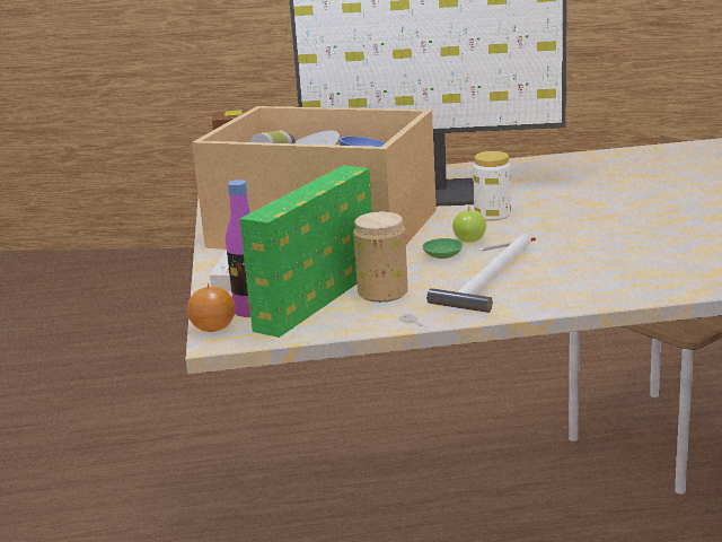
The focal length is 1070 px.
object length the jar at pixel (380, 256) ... 0.16 m
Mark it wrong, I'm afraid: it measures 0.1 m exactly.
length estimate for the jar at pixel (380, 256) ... 0.1 m
